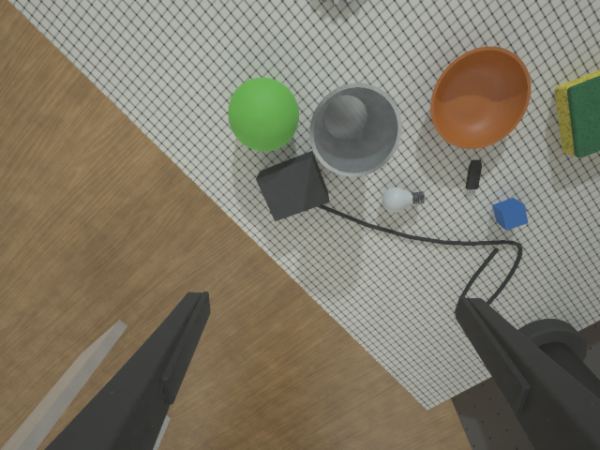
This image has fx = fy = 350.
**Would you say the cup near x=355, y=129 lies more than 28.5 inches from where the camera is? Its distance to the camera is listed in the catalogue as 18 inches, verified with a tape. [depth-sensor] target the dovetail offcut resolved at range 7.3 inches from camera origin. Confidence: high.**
no

